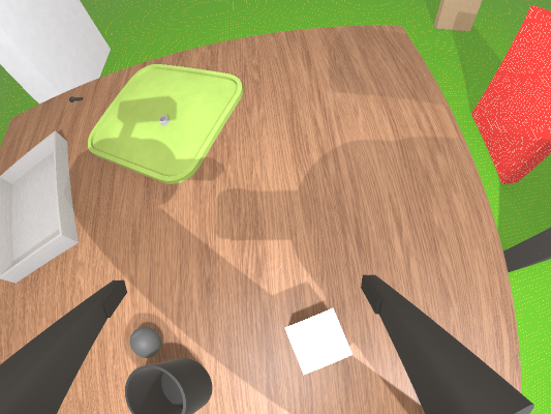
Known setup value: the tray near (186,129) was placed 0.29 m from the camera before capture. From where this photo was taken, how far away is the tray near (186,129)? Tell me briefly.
The z-distance from the camera to the tray near (186,129) is 0.29 m.
